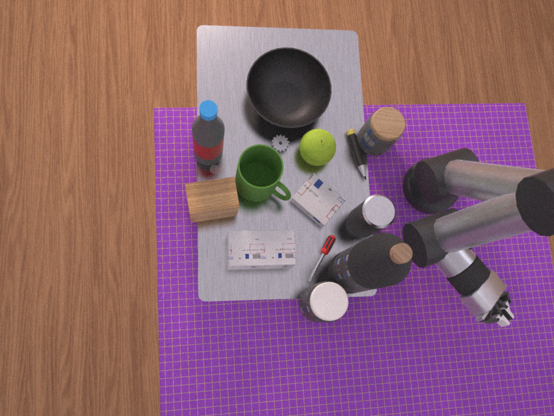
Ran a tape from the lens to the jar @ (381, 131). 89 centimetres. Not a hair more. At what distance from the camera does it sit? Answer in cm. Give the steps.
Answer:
Distance ≈ 89.0 cm (from the question)
Answer: 89.0 cm
